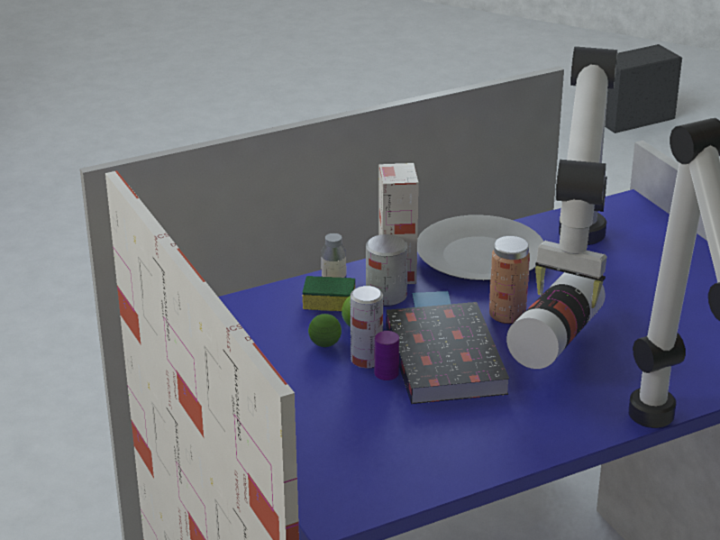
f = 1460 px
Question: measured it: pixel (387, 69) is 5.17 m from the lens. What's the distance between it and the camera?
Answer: 5.17 m.

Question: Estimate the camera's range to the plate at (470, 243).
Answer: Depth: 2.53 m.

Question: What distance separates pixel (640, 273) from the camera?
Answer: The depth is 2.45 m.

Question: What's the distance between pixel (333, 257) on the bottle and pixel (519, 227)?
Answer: I get 0.37 m.

